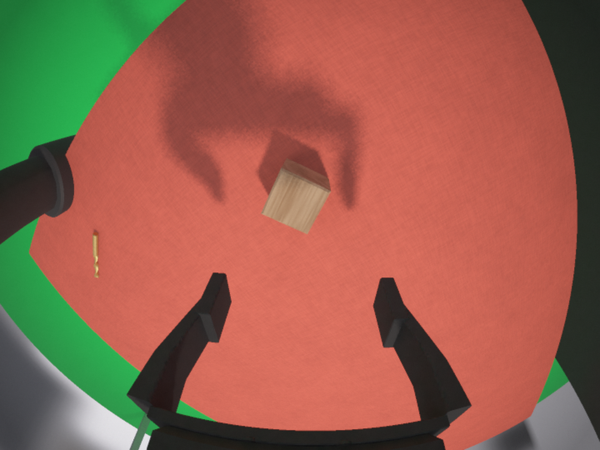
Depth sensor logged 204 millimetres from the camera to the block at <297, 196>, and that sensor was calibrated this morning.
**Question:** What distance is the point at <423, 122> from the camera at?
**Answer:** That's 209 millimetres.

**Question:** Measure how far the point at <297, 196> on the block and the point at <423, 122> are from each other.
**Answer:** Straight line: 139 millimetres.

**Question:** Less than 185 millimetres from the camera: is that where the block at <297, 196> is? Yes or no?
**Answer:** No.

